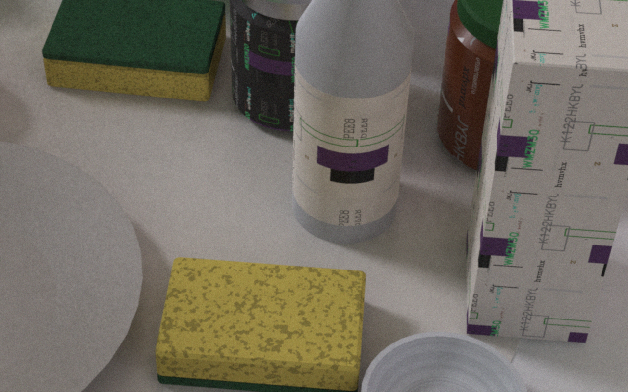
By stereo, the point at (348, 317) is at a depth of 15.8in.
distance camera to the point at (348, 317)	15.8in
